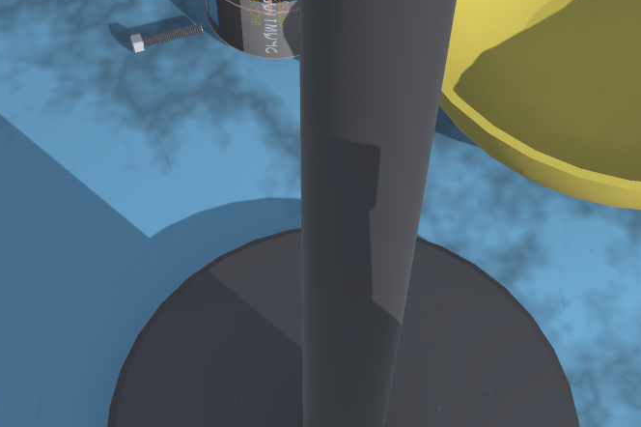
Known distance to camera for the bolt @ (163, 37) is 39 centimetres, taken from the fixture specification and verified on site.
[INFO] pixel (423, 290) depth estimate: 34 centimetres
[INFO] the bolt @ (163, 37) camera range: 39 centimetres
